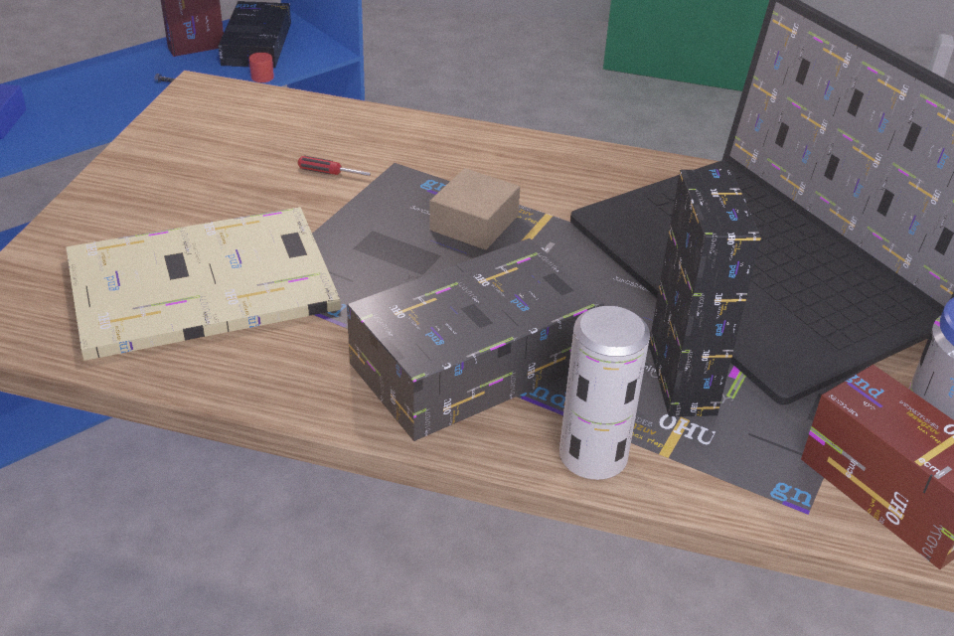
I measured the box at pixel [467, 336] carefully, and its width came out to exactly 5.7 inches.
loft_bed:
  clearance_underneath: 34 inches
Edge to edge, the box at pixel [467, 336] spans 5.7 inches.
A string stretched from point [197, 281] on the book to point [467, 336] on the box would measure 12.9 inches.
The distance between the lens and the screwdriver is 54.2 inches.
